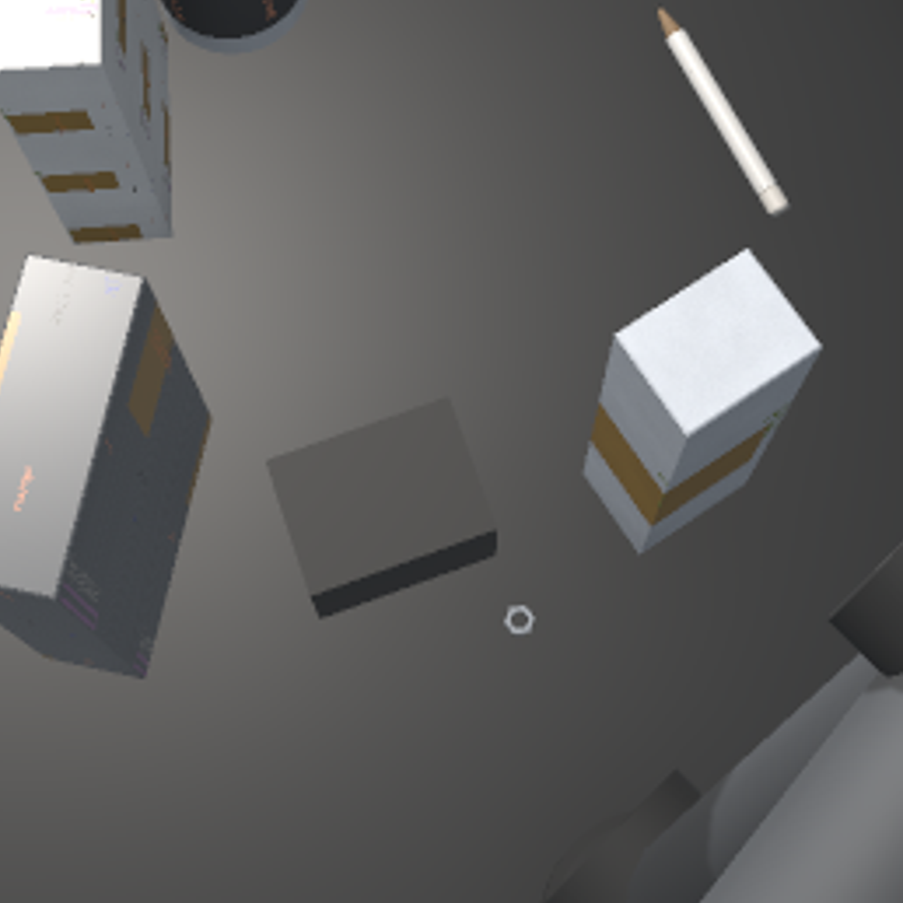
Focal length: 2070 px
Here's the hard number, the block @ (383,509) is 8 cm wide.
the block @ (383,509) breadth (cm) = 8
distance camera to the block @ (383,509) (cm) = 86
